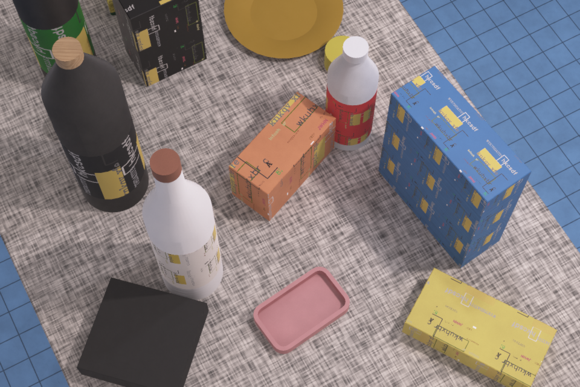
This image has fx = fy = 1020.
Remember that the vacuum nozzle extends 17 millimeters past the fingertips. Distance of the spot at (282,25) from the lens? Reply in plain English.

It's about 1427 millimeters away.

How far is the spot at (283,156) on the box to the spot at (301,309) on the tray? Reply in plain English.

Just about 190 millimeters.

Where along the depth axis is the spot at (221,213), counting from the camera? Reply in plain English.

It's about 1308 millimeters away.

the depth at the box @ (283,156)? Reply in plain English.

About 1252 millimeters.

